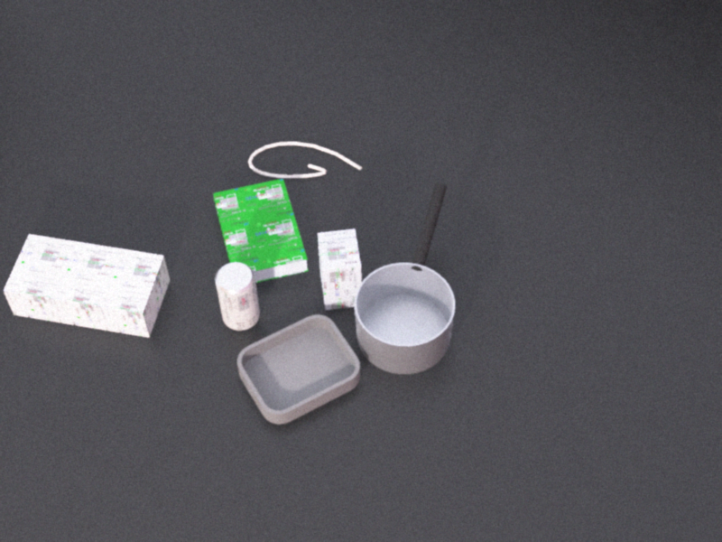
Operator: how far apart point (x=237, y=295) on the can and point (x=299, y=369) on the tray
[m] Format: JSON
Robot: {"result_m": 0.17}
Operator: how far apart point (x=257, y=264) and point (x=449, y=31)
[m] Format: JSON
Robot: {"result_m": 0.74}
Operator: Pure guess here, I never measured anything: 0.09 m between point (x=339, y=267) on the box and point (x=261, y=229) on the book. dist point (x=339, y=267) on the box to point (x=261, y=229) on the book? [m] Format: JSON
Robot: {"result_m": 0.23}
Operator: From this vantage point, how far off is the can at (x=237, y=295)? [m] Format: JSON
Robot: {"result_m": 1.99}
